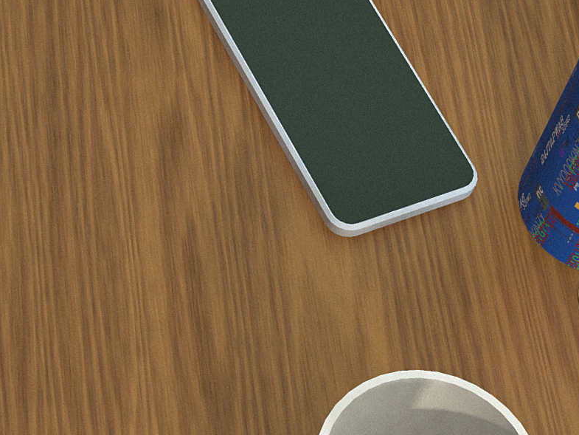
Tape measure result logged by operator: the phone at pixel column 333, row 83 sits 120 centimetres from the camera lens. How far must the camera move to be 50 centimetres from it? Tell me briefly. It works out to 70 centimetres.
